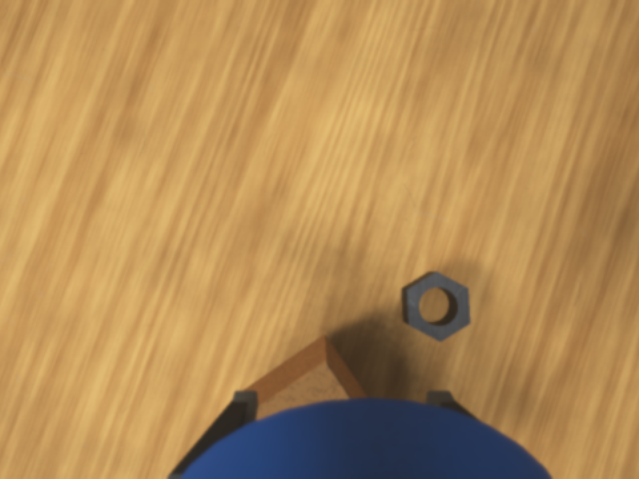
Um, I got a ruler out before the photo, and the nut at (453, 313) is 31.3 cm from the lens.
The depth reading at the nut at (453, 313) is 31.3 cm.
